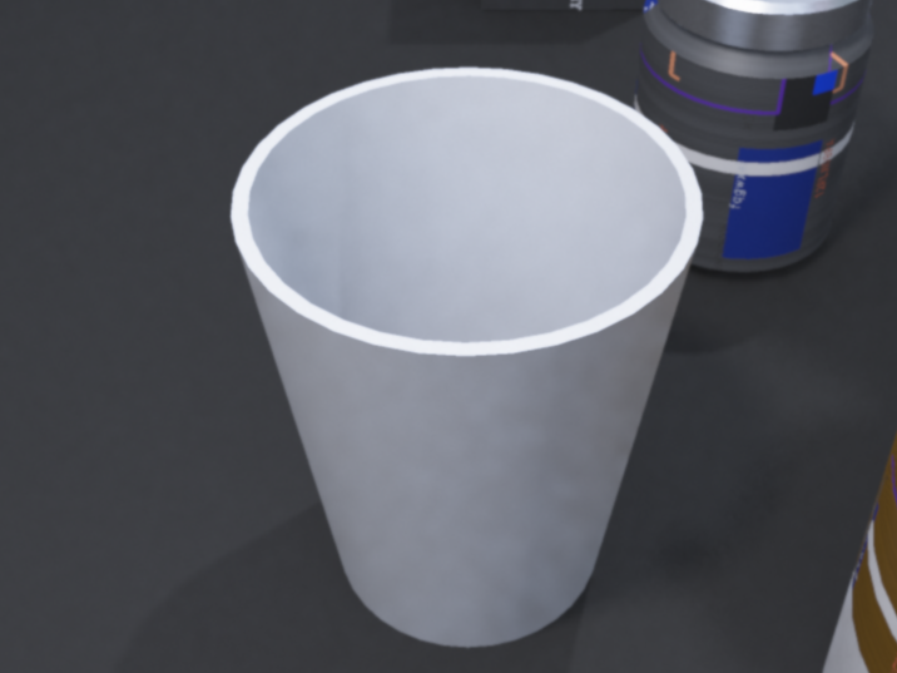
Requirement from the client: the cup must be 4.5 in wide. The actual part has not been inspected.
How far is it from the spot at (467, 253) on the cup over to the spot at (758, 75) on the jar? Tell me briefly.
I get 3.9 in.
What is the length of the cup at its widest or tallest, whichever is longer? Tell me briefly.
It's about 4.8 in long.
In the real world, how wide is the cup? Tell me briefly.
My estimate is 3.2 in.
